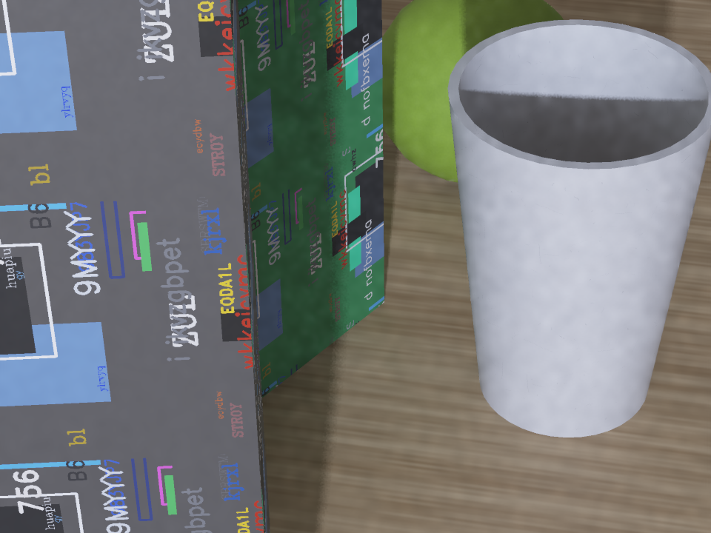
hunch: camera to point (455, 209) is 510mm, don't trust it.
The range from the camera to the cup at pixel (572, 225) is 534mm.
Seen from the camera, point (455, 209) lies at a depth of 687mm.
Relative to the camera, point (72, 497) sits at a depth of 402mm.
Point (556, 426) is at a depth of 593mm.
